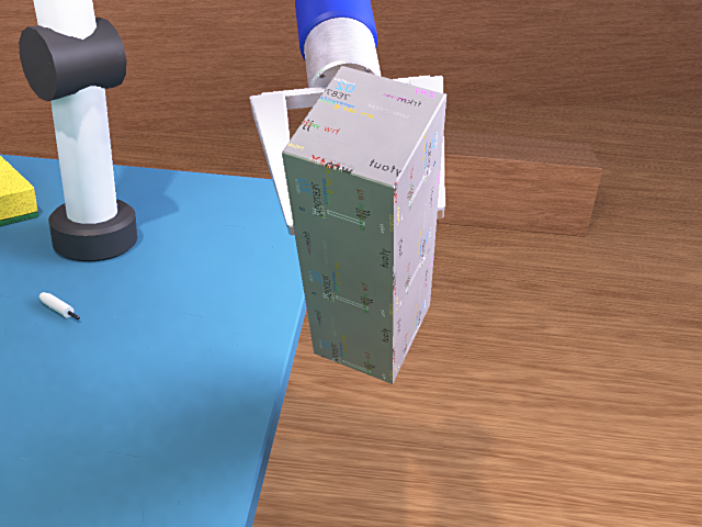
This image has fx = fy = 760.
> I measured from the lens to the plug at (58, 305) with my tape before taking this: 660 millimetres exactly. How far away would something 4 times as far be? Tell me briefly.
It works out to 2640 millimetres.
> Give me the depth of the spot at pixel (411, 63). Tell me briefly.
Depth: 3500 millimetres.
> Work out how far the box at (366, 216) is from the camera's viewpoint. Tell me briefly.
It's 401 millimetres away.
